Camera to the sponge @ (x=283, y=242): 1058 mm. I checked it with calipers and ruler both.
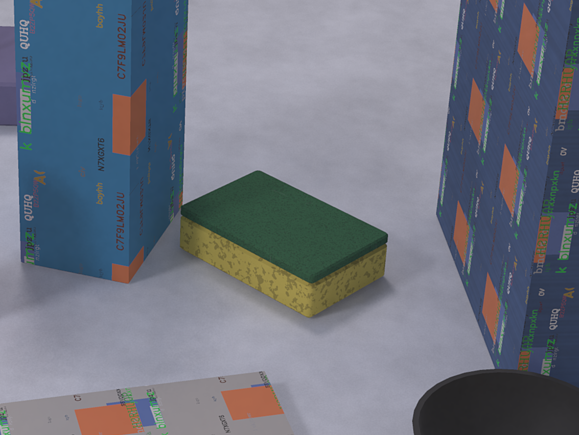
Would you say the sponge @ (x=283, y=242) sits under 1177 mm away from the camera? Yes
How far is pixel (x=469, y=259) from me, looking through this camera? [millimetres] 1068
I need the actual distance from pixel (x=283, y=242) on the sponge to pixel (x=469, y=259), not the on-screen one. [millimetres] 118
